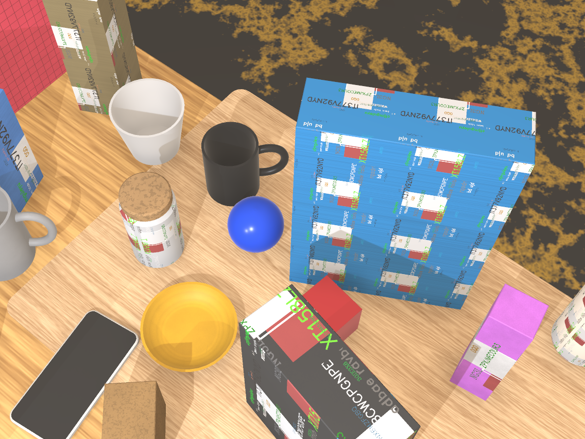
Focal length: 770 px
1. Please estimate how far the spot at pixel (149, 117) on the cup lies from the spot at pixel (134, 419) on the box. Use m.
0.419
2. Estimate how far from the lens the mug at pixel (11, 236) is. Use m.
0.852
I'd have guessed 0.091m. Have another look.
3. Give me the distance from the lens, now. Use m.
0.852
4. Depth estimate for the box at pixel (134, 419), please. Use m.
0.744
